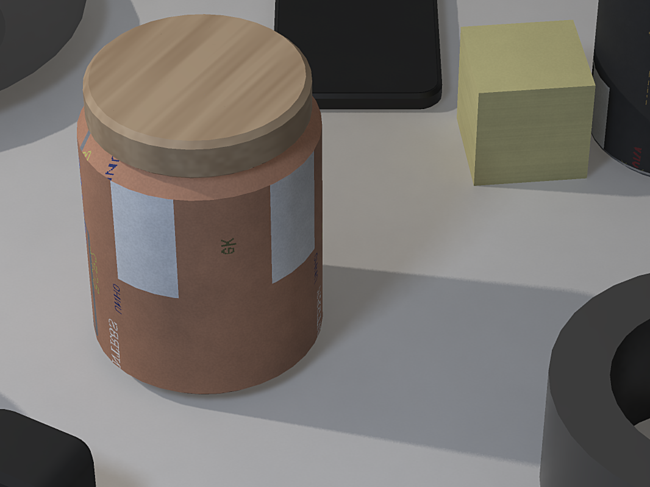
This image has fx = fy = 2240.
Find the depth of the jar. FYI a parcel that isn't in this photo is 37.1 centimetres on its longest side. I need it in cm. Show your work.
True span ≈ 12.9 cm
Edges: (199, 14), (199, 394)
Apparent span = 394 - 14 = 380 px
Distance = focal length × true span / apparent span = 2240 × 12.9 / 380 = 76.0 cm
